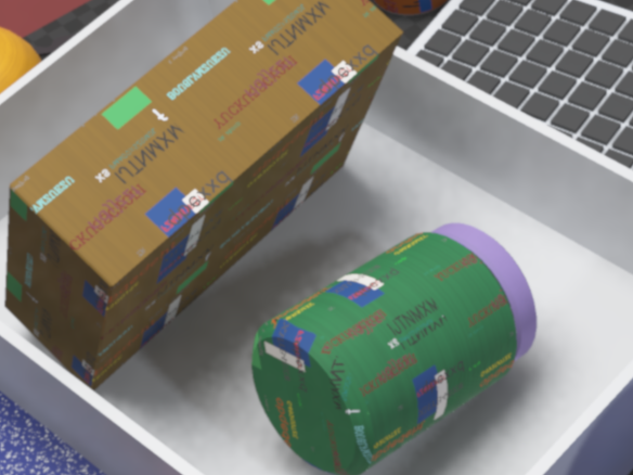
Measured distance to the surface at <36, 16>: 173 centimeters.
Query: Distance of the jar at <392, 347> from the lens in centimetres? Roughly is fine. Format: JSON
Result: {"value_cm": 63}
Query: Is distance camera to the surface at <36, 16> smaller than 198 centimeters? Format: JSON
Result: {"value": true}
